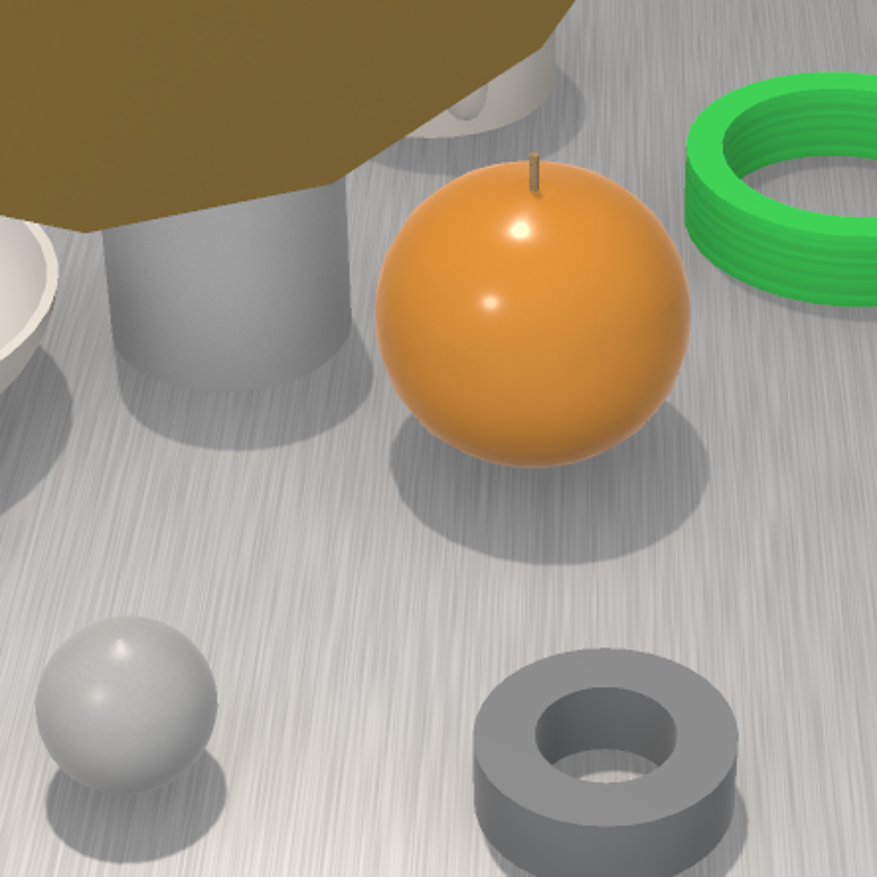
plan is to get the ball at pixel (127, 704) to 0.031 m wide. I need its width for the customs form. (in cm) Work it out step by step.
Depth: about 62.5 cm
Opposite edges: (36, 705), (216, 705)
Size in pixels = 216 - 36 = 180 px
Focal length: about 2830 px
Actual size = depth * size in pixels / focal length = 62.5 * 180 / 2830 = 4.0 cm
